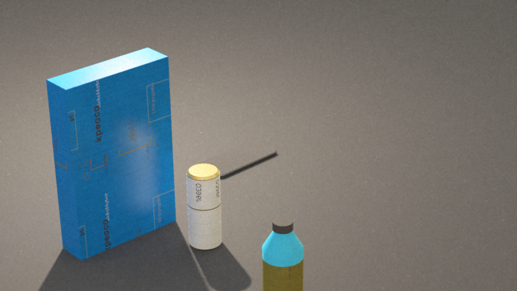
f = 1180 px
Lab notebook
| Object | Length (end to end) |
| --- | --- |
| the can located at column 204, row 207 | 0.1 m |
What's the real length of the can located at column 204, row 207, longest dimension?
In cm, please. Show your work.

Physical size ≈ 10.0 cm (your figure)
So the length is 10.0 cm.
